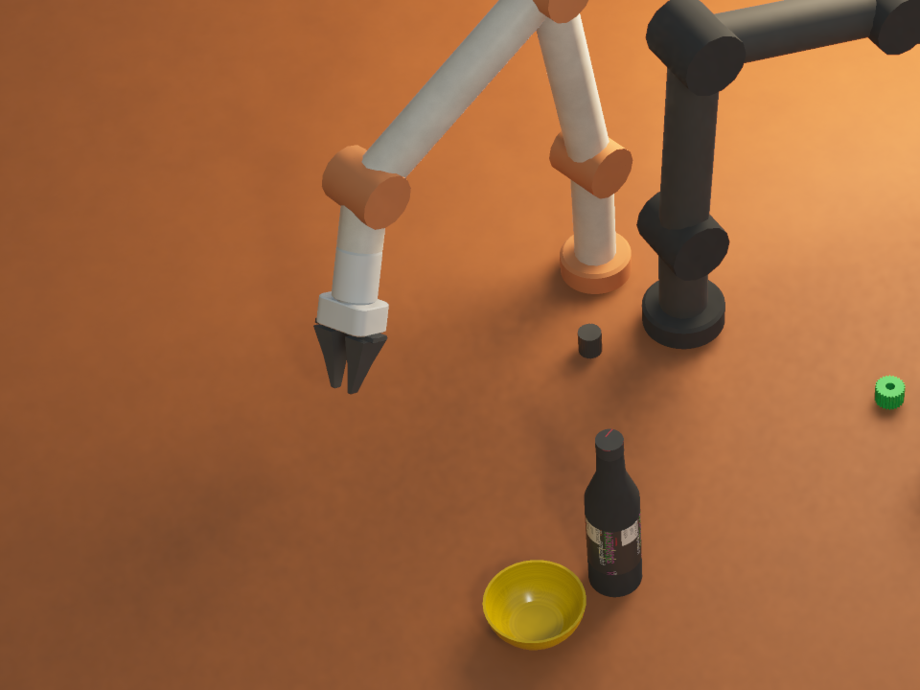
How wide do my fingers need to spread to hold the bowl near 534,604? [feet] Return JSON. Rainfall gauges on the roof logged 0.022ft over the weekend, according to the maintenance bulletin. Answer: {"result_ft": 0.4}
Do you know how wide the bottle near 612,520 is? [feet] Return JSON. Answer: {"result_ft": 0.2}
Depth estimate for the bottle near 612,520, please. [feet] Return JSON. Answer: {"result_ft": 8}
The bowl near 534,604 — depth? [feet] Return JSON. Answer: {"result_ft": 8.3}
